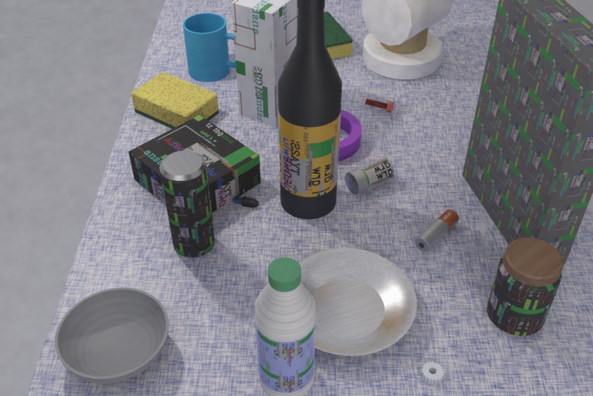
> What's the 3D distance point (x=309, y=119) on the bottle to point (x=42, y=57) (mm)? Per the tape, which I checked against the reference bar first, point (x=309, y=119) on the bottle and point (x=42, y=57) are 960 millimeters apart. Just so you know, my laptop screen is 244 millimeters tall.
960 millimeters
